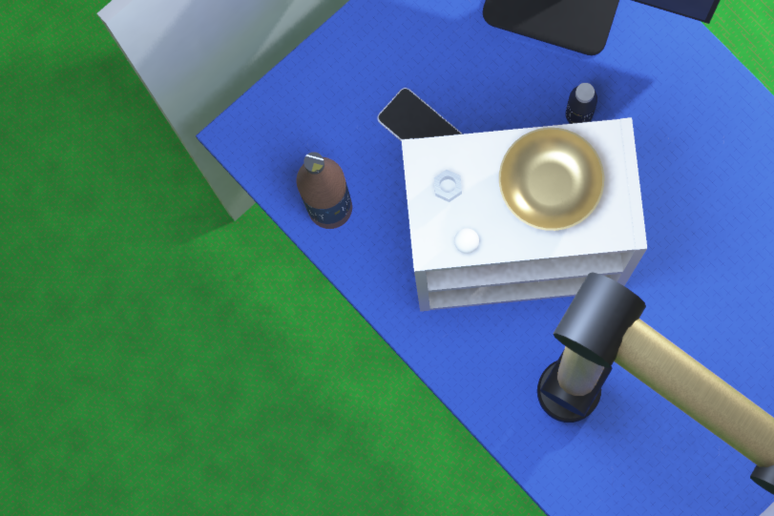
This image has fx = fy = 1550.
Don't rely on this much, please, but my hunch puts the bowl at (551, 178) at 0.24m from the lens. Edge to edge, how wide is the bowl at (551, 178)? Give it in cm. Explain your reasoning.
Distance ≈ 223.4 cm
Edges: (498, 179), (603, 179)
Apparent span = 603 - 498 = 105 px
Real span = distance × apparent span / focal length = 223.4 × 105 / 1550 = 15.1 cm
